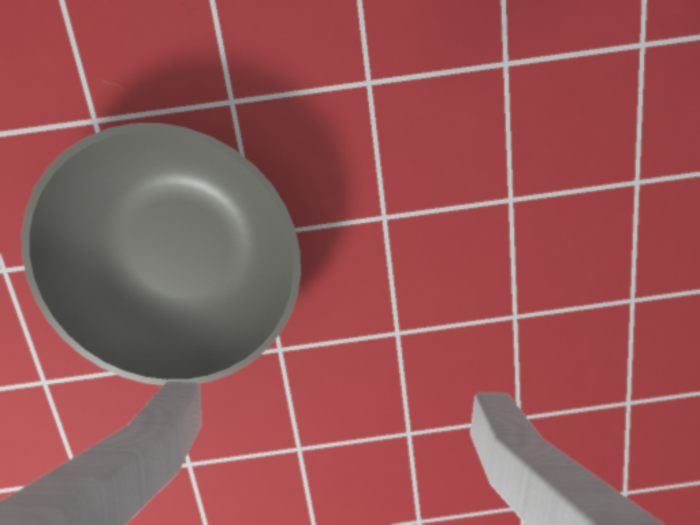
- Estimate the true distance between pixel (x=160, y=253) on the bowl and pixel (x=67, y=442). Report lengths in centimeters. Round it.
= 12
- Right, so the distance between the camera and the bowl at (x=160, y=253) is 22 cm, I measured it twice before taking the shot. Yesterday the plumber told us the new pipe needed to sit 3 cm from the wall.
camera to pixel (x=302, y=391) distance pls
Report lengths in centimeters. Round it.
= 25
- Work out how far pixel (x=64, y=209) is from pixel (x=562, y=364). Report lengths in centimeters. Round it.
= 24
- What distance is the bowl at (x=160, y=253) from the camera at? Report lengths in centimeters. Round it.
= 22
